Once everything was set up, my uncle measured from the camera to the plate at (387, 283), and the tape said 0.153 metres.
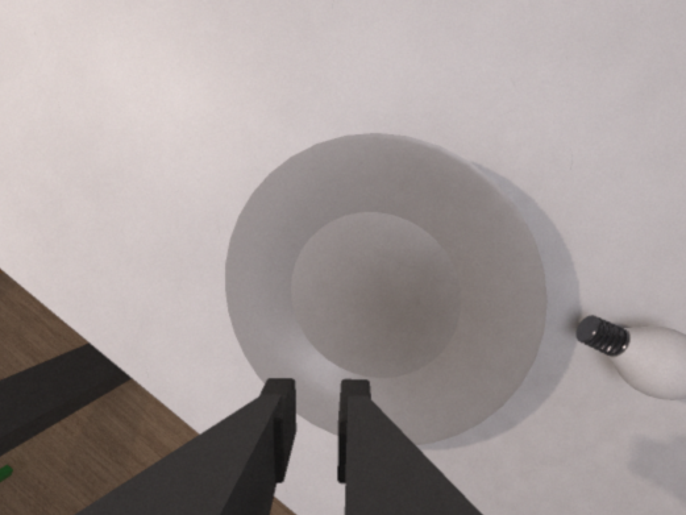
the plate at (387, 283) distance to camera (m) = 0.153
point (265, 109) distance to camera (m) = 0.159
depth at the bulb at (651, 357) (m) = 0.107
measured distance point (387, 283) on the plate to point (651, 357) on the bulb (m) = 0.103
